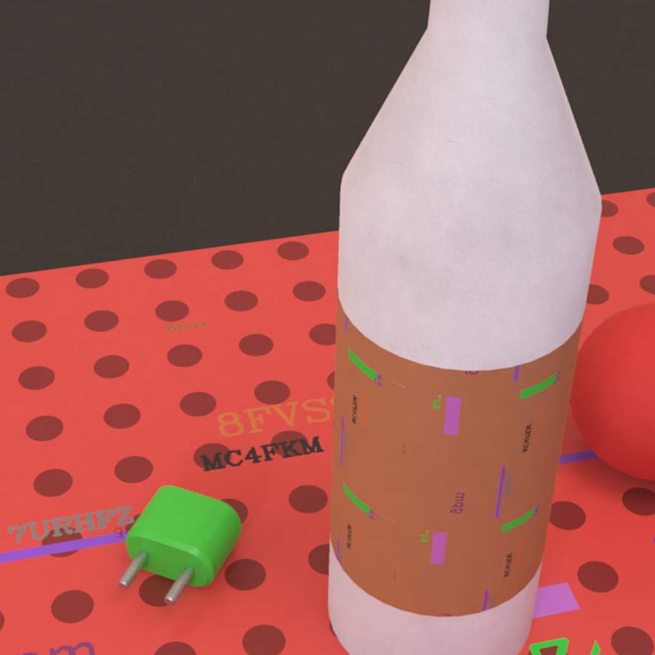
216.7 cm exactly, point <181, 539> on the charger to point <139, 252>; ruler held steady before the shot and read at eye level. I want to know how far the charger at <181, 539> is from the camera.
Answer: 67.7 cm
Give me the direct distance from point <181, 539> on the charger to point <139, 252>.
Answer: 216.7 cm
